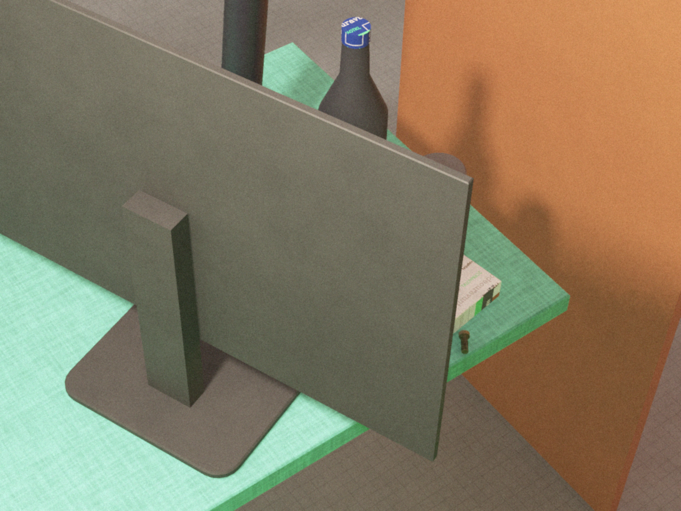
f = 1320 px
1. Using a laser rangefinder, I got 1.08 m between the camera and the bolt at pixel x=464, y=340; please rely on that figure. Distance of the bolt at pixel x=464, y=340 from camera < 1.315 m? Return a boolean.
True
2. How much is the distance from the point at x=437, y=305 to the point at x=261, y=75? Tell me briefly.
Straight line: 0.352 m.
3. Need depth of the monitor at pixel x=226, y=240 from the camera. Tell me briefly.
0.888 m.
